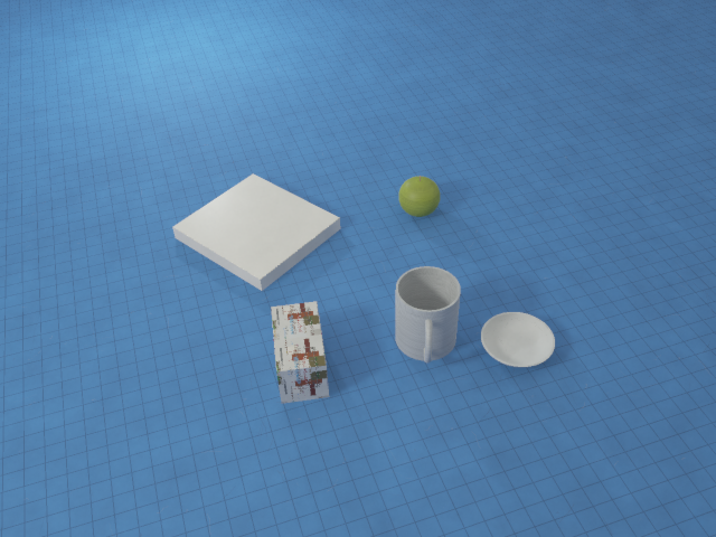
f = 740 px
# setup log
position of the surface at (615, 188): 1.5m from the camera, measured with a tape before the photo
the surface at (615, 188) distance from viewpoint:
1.5m.
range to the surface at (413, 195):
1.4m.
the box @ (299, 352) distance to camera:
1.11m.
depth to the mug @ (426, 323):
1.11m.
